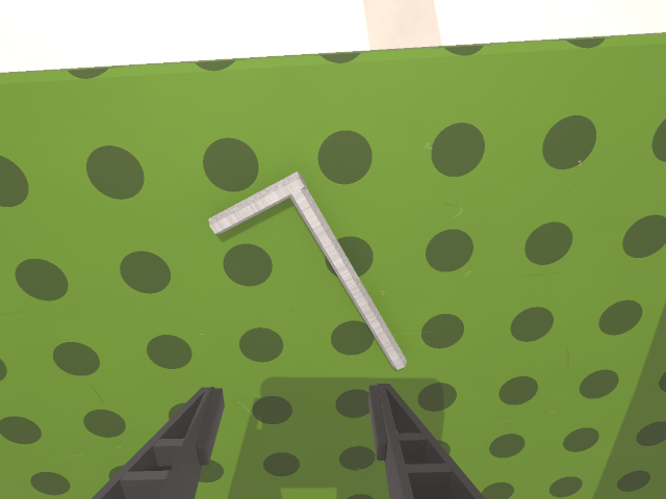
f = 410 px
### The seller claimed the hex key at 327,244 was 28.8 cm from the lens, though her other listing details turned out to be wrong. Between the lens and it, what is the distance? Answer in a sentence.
I'd estimate 11.8 cm.

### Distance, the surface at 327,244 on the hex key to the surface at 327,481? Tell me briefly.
Around 11.5 cm.

